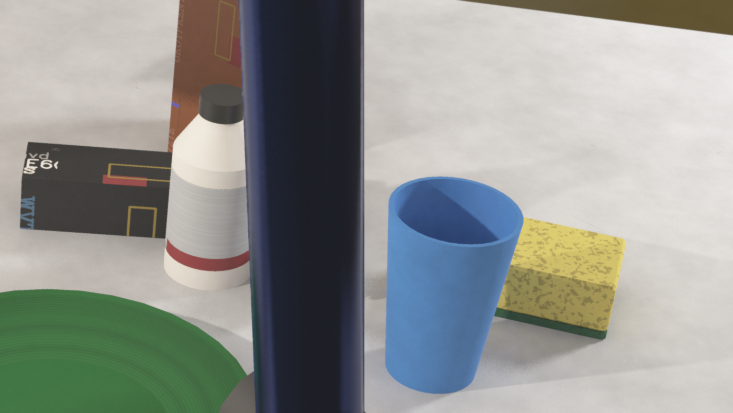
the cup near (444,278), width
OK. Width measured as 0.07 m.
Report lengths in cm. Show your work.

Real size ~ 7.0 cm (given)
No estimate is needed, so the answer is 7.0 cm.
